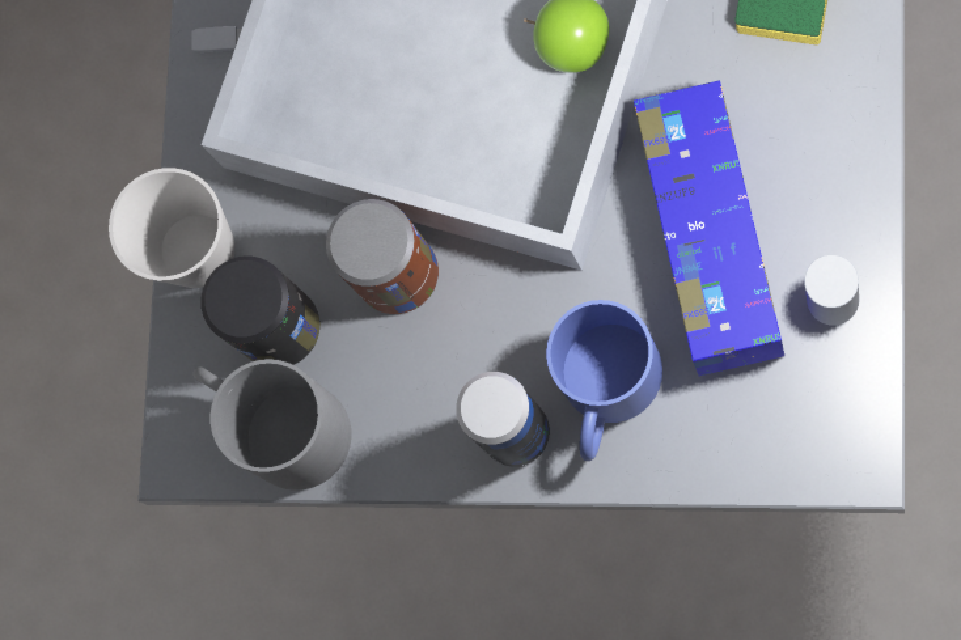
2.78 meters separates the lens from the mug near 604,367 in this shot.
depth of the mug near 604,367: 2.78 meters.
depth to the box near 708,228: 2.71 meters.
